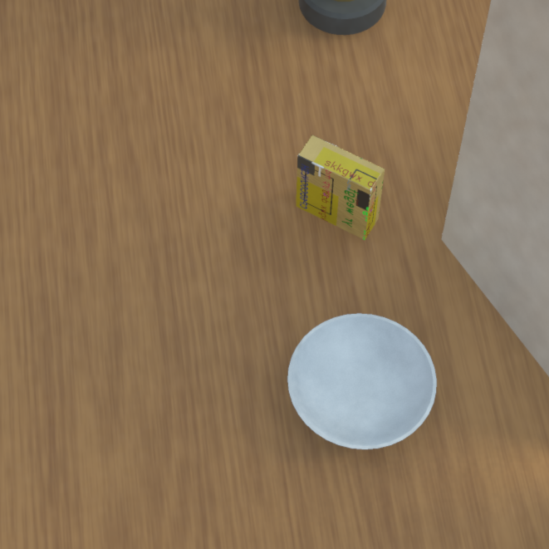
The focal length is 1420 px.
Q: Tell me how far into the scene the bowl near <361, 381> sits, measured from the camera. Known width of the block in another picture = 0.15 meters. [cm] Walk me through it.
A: Actual size: about 13.3 cm
Opposite edges: (288, 381), (435, 381)
Size in pixels = 435 - 288 = 147 px
Distance = focal length * actual size / size in pixels = 1420 * 13.3 / 147 = 128.5 cm
